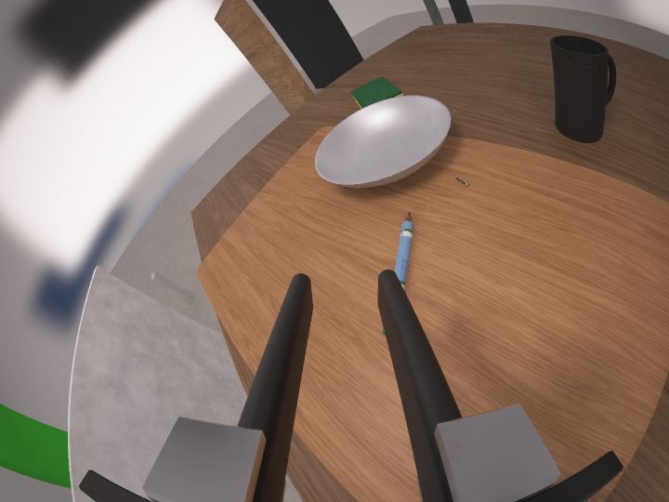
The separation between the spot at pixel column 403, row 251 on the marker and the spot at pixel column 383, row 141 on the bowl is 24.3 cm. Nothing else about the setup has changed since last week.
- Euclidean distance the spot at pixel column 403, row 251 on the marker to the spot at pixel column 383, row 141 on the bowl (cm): 24.3
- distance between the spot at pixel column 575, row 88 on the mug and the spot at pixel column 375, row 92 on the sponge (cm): 40.9
